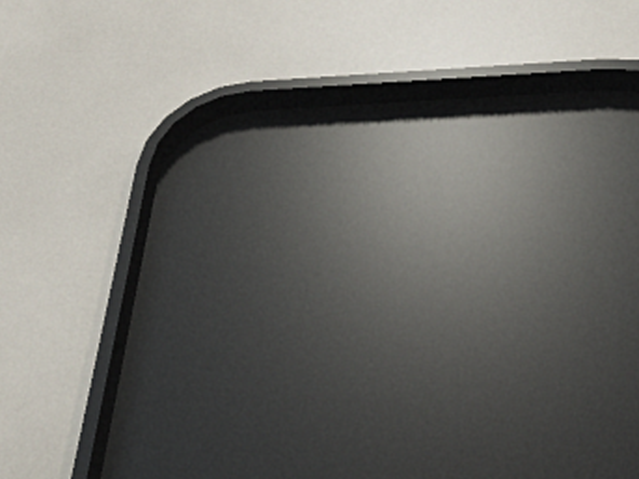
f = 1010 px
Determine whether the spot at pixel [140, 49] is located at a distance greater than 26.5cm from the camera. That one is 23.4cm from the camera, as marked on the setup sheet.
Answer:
no
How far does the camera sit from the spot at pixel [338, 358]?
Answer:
approximately 17.6cm
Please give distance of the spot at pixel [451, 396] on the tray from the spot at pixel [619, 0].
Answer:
approximately 10.2cm
